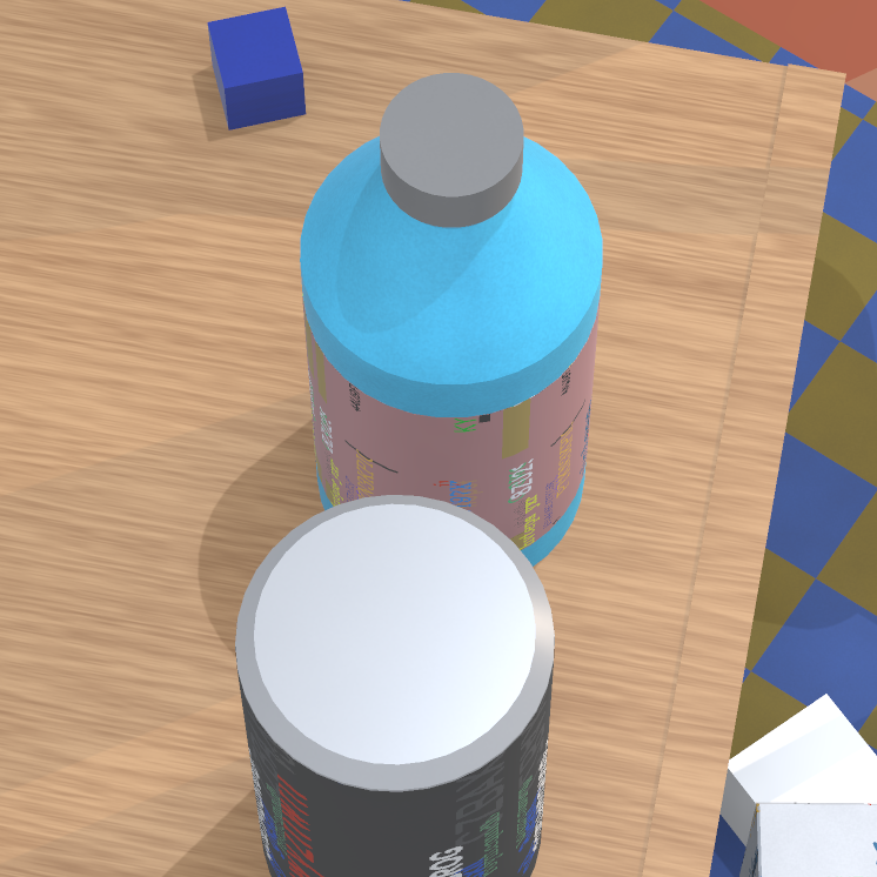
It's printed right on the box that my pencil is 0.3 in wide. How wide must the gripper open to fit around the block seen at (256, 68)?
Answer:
0.9 in
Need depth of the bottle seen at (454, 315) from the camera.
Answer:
29 in
